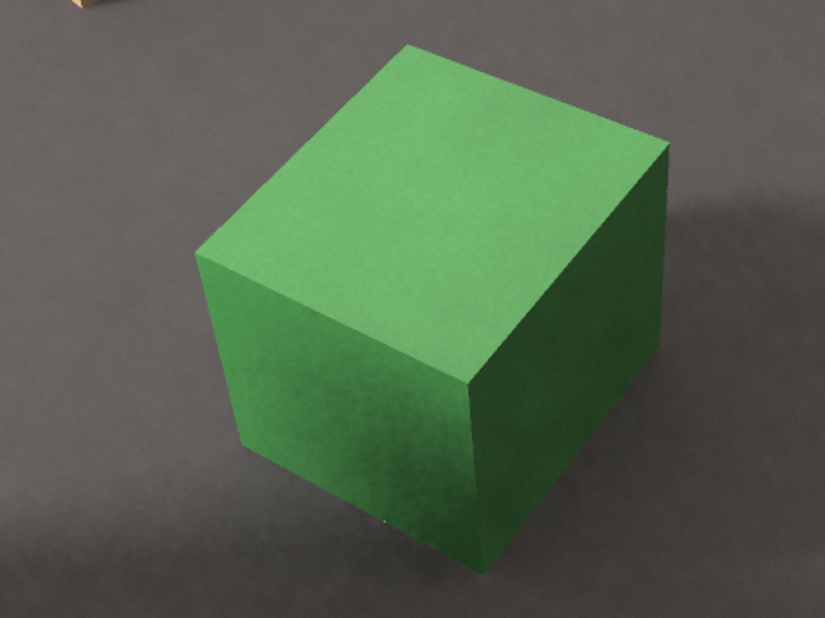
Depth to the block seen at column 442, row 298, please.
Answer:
approx. 199 mm
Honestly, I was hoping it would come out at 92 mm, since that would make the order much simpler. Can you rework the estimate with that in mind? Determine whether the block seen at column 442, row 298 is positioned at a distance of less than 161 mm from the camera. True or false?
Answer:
false
